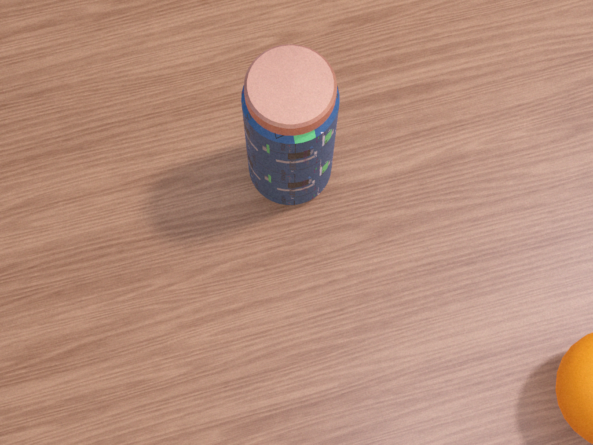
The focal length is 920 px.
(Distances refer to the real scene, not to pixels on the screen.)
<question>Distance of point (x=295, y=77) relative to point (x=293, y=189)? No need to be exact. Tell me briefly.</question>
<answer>About 11 centimeters apart.</answer>
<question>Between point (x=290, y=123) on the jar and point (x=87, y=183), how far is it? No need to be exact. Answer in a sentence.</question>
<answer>That's roughly 21 centimeters.</answer>
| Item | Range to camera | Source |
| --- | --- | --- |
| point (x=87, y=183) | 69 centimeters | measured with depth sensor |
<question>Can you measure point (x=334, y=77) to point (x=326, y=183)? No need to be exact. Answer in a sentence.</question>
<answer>I get 13 centimeters.</answer>
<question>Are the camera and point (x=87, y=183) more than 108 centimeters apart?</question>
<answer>no</answer>
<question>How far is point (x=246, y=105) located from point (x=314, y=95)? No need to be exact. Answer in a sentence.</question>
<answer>It comes to 4 centimeters.</answer>
